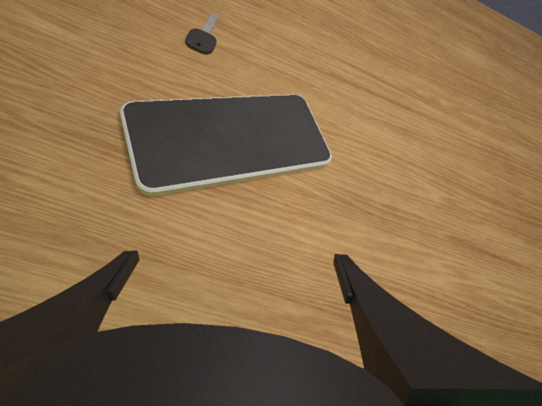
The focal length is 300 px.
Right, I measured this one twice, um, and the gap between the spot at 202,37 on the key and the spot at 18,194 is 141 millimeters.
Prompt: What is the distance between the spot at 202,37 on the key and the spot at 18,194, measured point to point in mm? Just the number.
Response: 141

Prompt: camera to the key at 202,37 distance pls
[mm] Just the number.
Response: 198

